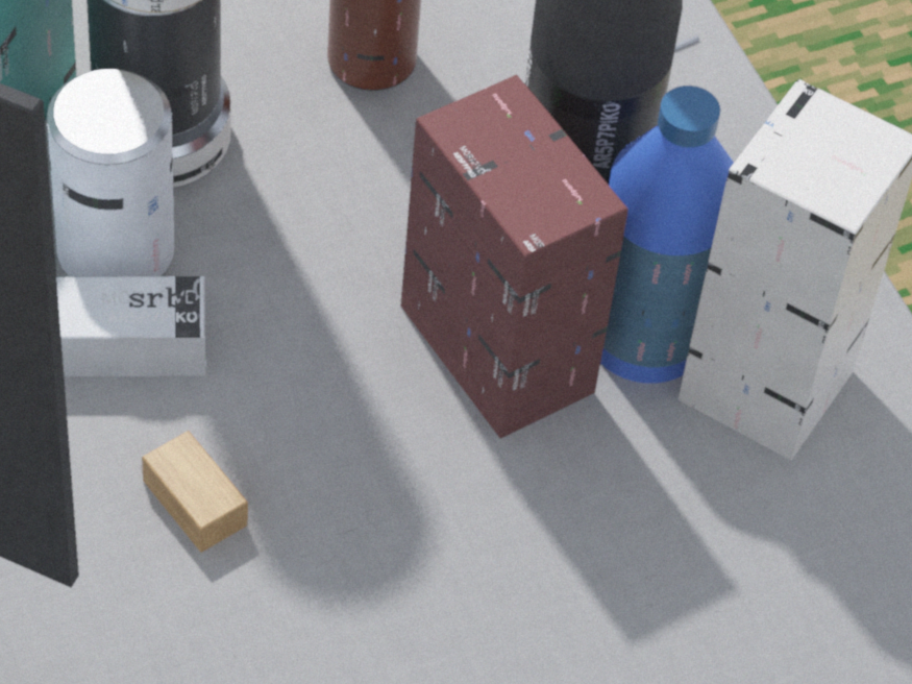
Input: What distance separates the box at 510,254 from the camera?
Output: Estimated at 147 cm.
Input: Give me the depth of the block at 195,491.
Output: I'd estimate 153 cm.
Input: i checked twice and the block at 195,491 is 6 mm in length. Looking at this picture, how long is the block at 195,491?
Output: It looks closer to 6 cm, so I'd double-check that 6 mm.
